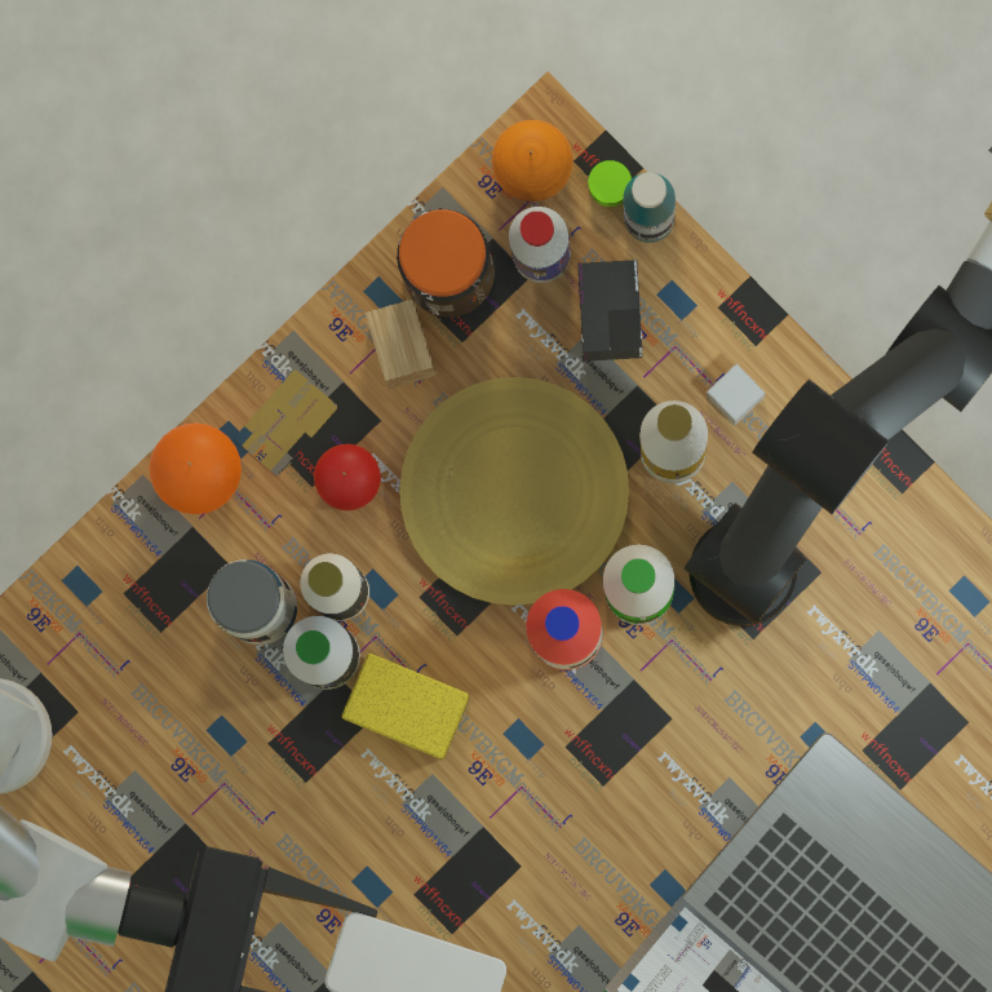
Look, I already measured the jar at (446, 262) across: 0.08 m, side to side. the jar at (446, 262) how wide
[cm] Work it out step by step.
Physical span = 8.0 cm, as given
So the width is 8.0 cm.
